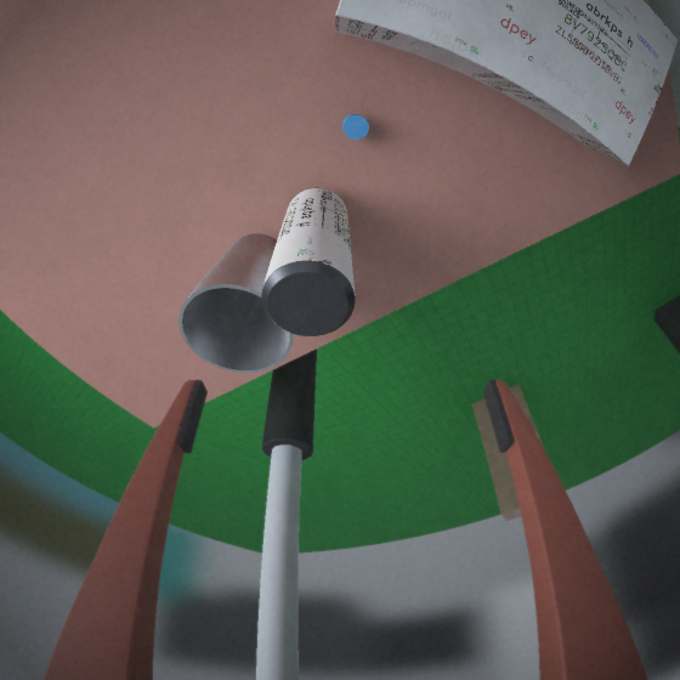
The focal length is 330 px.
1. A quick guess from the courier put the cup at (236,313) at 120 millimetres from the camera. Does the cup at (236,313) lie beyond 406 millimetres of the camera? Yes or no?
No.
